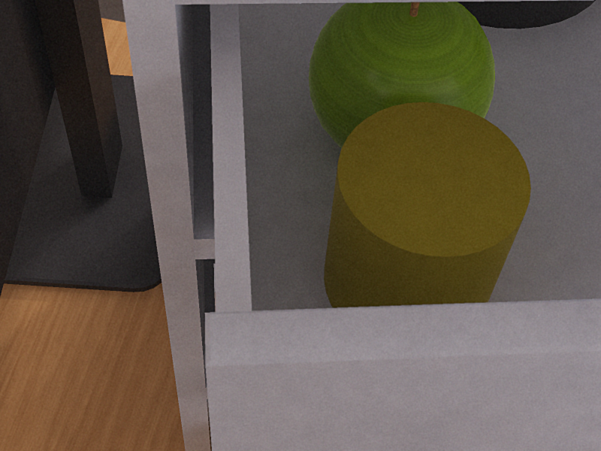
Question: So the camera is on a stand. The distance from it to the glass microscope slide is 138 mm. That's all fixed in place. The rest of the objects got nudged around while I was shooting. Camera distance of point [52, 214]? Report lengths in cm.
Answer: 76.4 cm

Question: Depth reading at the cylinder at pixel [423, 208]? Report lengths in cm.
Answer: 26.4 cm

